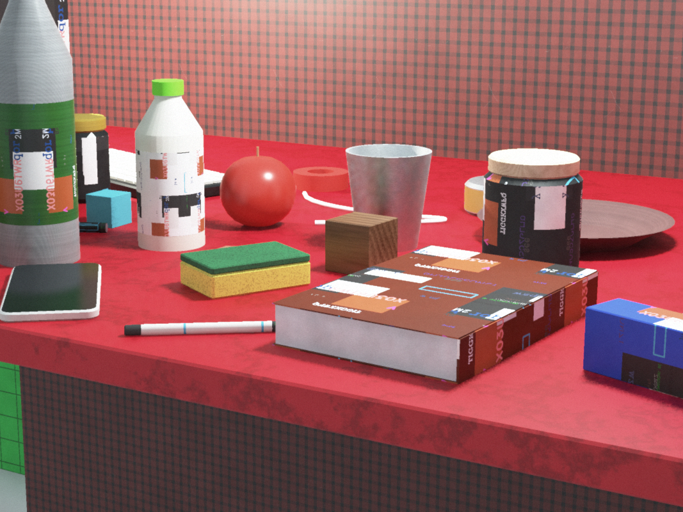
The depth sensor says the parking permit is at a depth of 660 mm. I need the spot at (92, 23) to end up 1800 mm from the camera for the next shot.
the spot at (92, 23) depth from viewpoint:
2115 mm.
